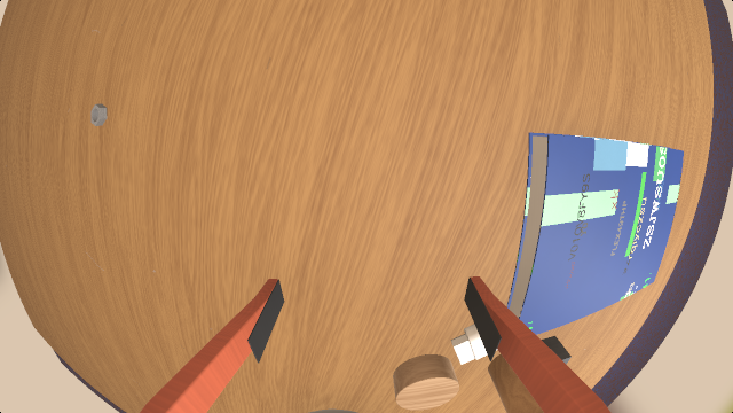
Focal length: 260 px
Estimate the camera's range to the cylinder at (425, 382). about 13.7 cm
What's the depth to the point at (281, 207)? about 12.3 cm
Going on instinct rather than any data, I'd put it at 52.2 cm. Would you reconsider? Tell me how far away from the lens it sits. about 12.3 cm
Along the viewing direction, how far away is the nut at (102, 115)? about 9.8 cm
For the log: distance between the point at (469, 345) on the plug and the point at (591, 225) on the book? about 10.5 cm
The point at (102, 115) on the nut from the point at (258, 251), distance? about 14.2 cm
